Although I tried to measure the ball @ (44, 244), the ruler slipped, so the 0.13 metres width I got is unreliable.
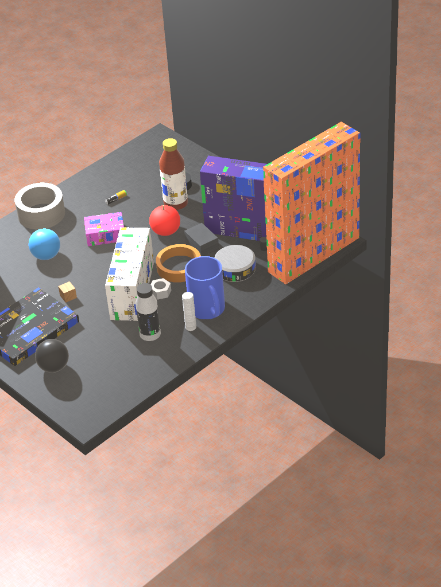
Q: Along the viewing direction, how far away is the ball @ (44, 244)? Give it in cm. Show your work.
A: True size ~ 6.5 cm
Endpoints: (33, 233), (55, 255)
Size in the image = sqrt((55 - 33)**2 + (255 - 233)**2) = 31 px
Focal length ~ 1410 px
Depth = focal length * true size / size in the image = 1410 * 6.5 / 31 = 295.6 cm
